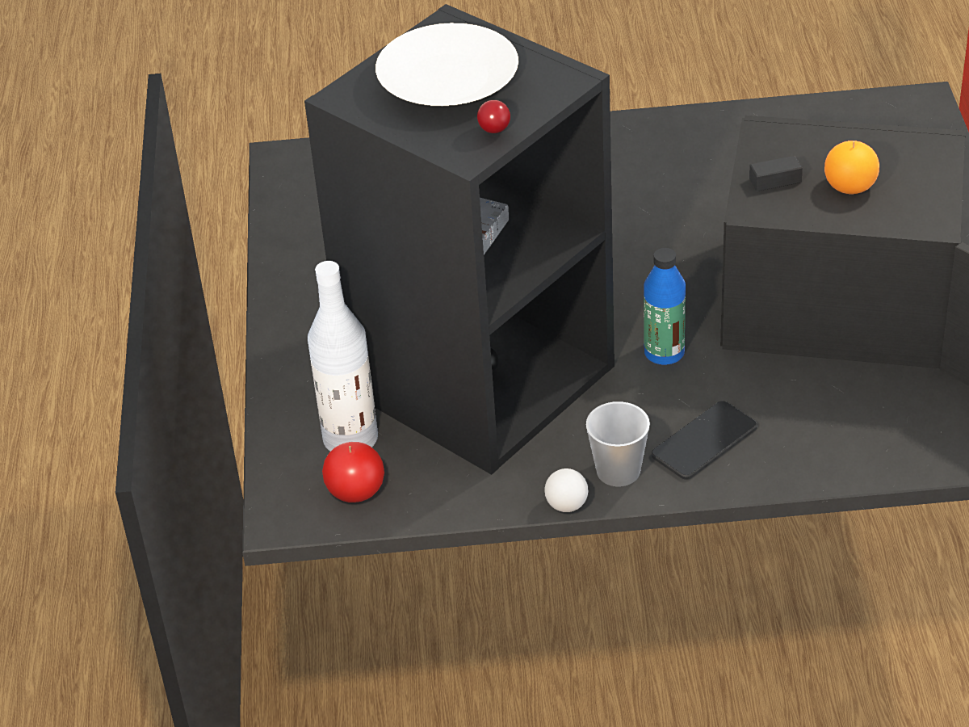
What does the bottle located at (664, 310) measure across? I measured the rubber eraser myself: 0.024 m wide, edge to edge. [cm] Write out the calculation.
Depth ≈ 286.9 cm
Edges: (643, 306), (685, 306)
Size in the image = 685 − 643 = 42 px
Focal length ≈ 2090 px
Real size = depth × size in the image / focal length = 286.9 × 42 / 2090 = 5.8 cm
